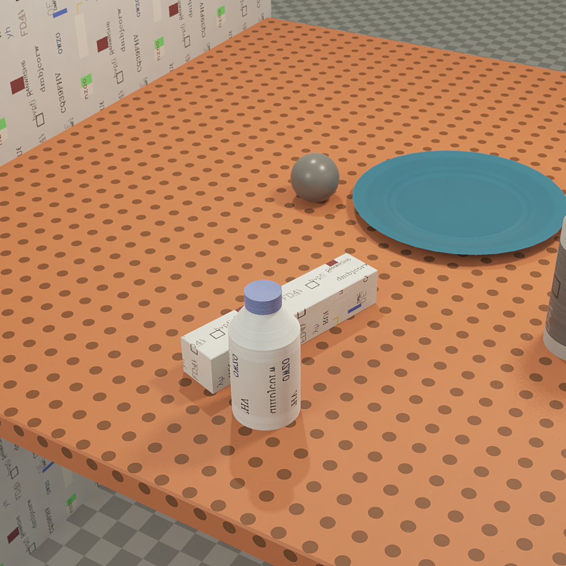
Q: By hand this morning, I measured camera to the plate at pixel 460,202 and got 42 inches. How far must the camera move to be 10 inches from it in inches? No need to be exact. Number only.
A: 32
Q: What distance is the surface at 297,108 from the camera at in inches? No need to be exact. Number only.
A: 51
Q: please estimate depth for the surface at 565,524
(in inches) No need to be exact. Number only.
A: 27
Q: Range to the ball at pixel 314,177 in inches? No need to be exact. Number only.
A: 41
